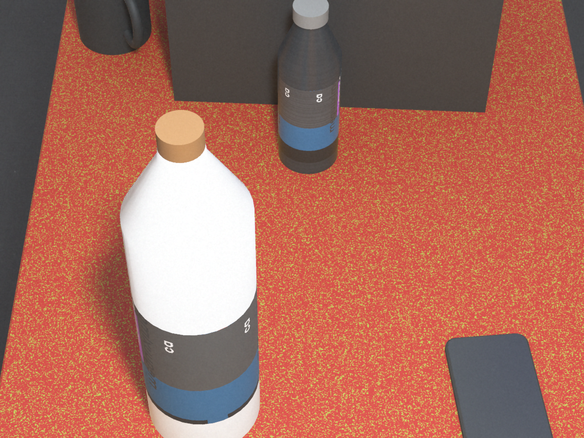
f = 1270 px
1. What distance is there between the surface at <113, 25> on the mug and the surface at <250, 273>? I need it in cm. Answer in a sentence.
The distance is about 47.1 cm.
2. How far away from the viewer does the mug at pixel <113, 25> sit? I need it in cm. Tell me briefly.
Around 124.4 cm.
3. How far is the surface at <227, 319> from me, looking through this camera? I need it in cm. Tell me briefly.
Around 86.3 cm.
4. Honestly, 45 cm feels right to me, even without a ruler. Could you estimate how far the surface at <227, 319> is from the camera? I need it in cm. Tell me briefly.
86.3 cm.
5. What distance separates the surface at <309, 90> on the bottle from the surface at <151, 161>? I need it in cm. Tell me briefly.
About 31.6 cm, straight-line.
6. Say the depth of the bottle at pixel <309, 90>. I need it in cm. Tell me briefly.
About 108.9 cm from the camera.
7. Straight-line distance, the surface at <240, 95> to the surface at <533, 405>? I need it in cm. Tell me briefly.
Looks like 42.1 cm.
